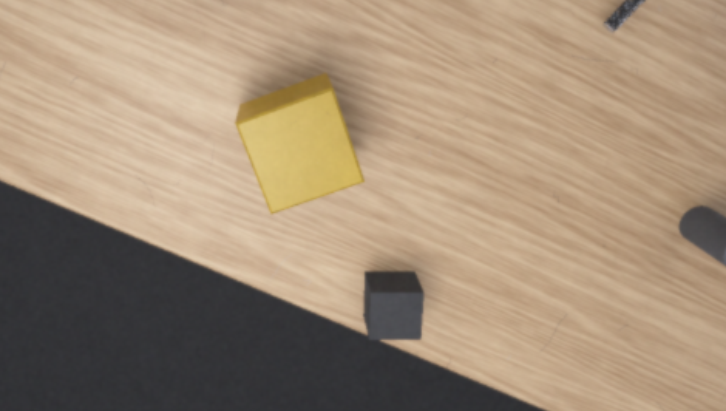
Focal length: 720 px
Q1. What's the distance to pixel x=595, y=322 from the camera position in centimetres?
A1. 45.6

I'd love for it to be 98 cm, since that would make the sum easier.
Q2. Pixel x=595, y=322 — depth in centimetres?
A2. 45.6

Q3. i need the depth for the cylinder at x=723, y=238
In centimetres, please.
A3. 40.1

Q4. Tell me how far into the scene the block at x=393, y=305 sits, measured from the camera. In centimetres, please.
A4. 40.5

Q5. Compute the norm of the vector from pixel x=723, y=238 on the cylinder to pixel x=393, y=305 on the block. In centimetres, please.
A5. 17.4

